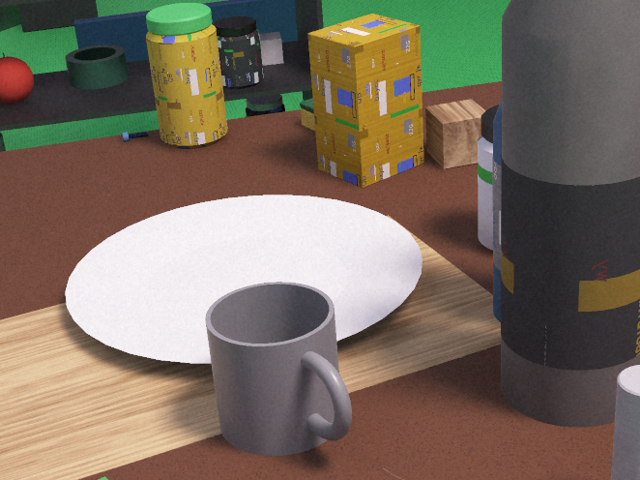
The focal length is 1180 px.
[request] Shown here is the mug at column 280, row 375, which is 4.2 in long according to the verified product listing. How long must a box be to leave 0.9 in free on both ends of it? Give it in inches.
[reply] 6
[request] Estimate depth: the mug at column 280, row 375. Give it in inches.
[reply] 26.3
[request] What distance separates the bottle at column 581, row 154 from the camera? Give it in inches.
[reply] 24.1
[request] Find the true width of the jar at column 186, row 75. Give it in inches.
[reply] 2.5
